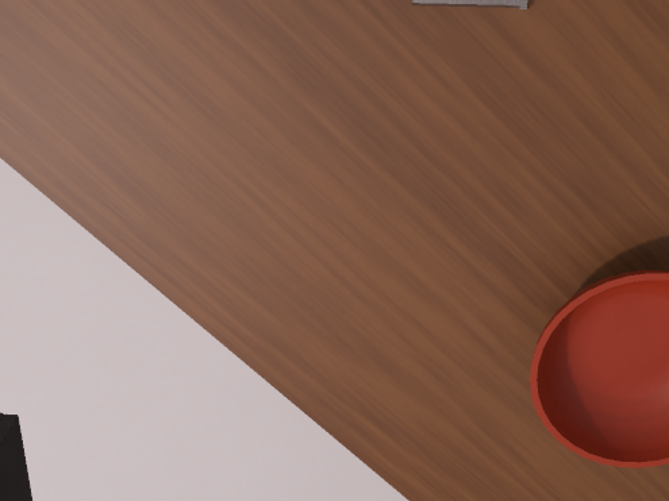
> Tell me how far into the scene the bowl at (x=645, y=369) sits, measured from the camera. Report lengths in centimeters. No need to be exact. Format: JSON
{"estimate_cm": 43}
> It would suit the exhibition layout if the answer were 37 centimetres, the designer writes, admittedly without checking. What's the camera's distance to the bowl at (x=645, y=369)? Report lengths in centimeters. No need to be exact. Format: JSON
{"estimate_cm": 43}
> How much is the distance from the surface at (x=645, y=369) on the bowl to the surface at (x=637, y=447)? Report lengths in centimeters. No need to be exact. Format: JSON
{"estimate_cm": 4}
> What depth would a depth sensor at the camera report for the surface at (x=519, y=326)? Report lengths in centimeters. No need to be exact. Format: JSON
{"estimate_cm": 43}
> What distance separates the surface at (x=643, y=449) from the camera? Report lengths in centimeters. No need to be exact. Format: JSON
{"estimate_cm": 43}
